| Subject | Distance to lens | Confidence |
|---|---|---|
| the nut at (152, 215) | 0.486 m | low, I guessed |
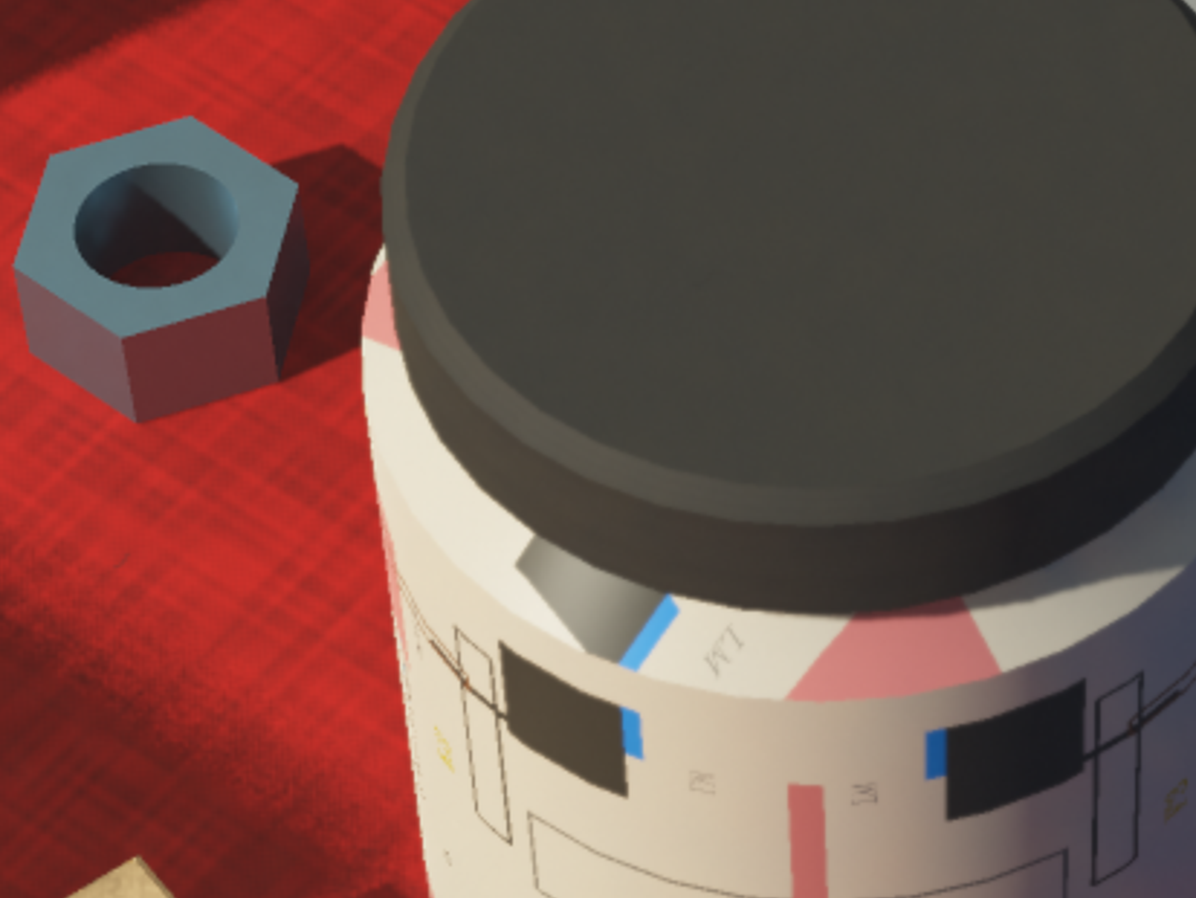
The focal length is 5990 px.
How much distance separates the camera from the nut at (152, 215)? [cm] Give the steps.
Real size ≈ 2.9 cm
Edge pixels: (24, 309), (302, 229)
Size in the image = √((302 - 24)² + (309 - 229)²) = 289 px
Depth = focal length · real size / size in the image = 5990 · 2.9 / 289 = 60.1 cm
